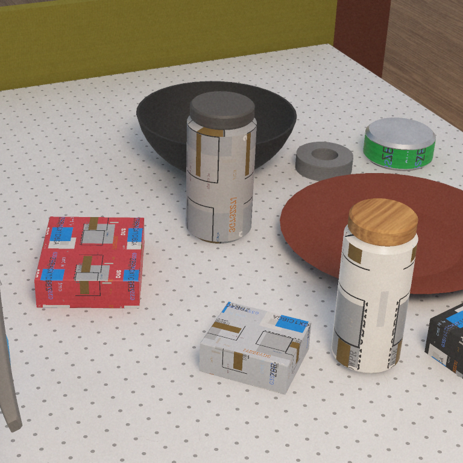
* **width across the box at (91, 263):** 3.9 inches
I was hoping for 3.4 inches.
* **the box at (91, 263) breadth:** 3.9 inches
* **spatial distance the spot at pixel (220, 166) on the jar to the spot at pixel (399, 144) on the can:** 11.3 inches
